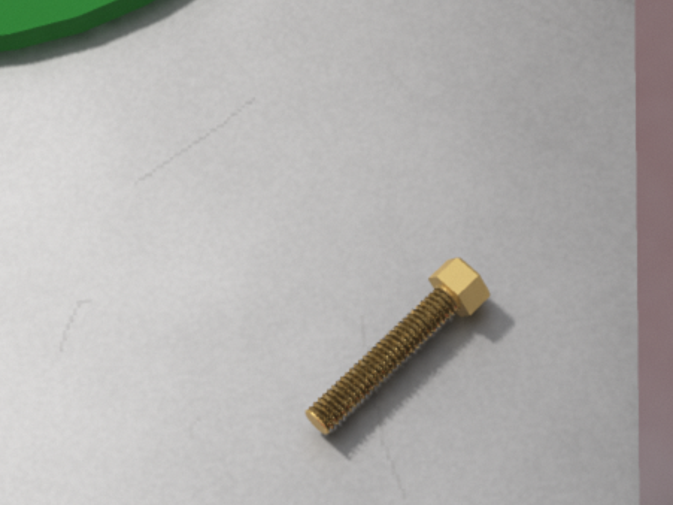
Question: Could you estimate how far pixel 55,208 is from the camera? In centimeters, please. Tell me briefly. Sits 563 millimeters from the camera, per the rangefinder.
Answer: Using the given value, 56.3cm.

